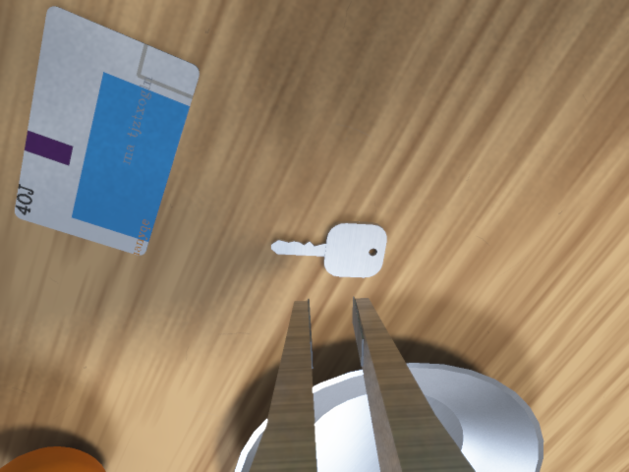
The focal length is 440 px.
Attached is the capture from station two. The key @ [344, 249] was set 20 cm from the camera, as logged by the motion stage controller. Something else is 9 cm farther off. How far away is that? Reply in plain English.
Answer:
It works out to 29 cm.
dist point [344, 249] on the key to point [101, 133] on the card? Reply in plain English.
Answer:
The 3D distance between point [344, 249] on the key and point [101, 133] on the card comes to 11 cm.
